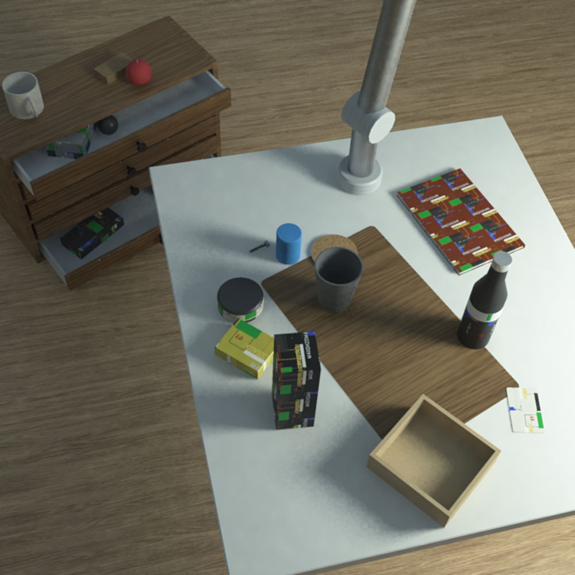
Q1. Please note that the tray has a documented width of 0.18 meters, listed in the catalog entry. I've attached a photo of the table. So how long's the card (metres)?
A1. 0.09 meters

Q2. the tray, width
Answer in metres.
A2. 0.18 meters

